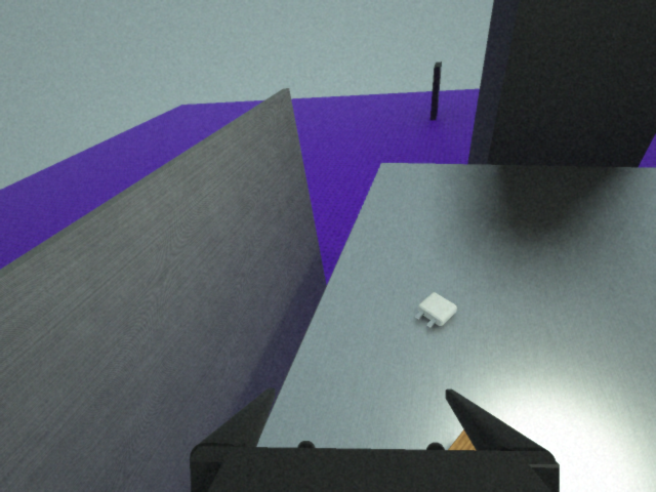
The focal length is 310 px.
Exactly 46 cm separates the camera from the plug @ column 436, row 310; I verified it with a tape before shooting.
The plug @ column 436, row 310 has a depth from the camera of 46 cm.
